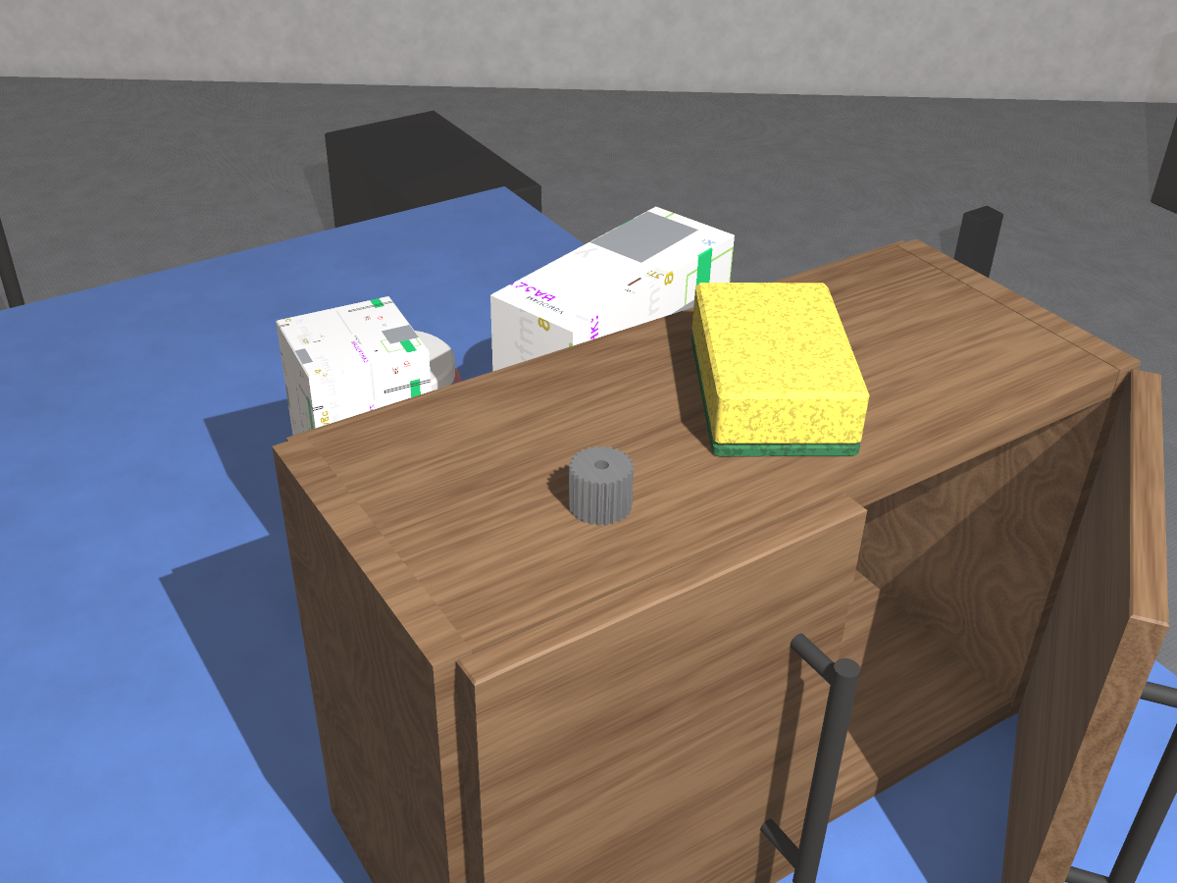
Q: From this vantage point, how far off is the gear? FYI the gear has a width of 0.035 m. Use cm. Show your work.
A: Actual size = 3.5 cm (your figure)
Edge pixels: (569, 485), (632, 485)
Size in pixels = 632 - 569 = 63 px
Focal length ≈ 1240 px
Distance from the camera = focal length * actual size / size in pixels = 1240 * 3.5 / 63 = 68.9 cm
